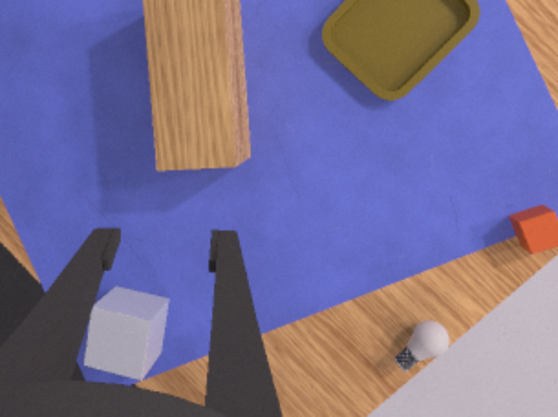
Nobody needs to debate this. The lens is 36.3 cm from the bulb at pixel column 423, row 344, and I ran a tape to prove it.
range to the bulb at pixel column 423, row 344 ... 36.3 cm
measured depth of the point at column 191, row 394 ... 41.1 cm
